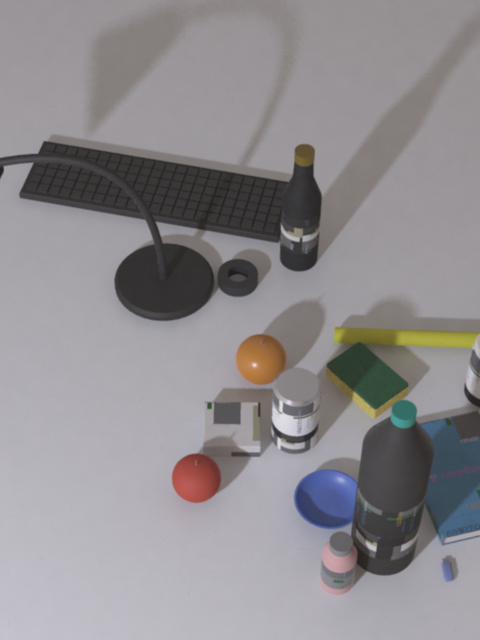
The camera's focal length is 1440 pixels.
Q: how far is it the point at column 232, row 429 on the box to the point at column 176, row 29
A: I get 0.93 m.
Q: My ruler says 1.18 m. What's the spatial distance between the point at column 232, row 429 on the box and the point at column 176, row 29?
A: It's 1.18 m.
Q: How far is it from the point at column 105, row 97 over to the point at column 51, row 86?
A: I get 0.13 m.
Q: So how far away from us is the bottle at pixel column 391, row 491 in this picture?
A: The depth is 2.24 m.
